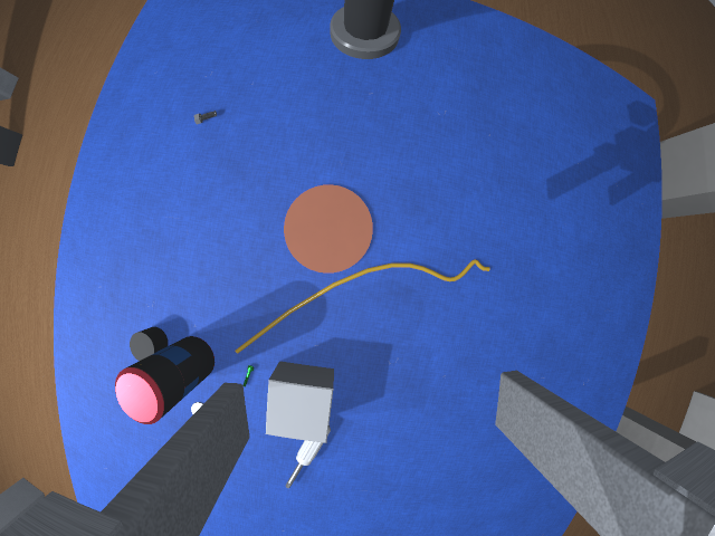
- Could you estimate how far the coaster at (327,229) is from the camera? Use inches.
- 13.8 inches
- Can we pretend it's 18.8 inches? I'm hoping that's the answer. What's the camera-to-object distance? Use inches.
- 13.8 inches
